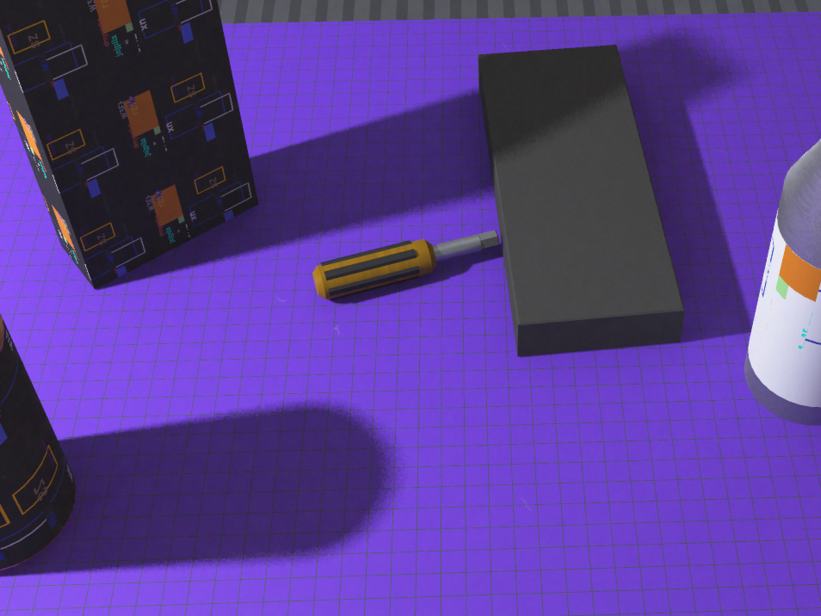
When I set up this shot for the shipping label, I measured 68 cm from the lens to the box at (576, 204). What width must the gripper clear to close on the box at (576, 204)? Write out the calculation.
Depth = 68.0 cm (given)
Edge pixels: (496, 210), (652, 187)
Span in the image = √((652 − 496)² + (210 − 187)²) = 158 px
Focal length ≈ 1320 px
Physical span = depth × span in the image / focal length = 68.0 × 158 / 1320 = 8.1 cm
